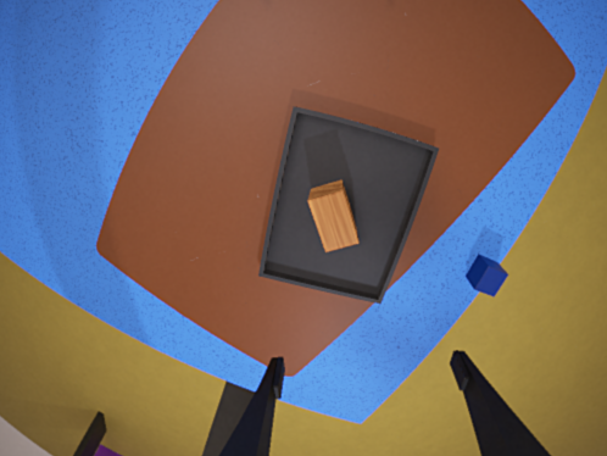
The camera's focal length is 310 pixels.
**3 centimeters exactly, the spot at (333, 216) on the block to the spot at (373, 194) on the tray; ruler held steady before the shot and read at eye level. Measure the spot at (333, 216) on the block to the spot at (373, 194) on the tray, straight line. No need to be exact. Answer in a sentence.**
I get 3 centimeters.

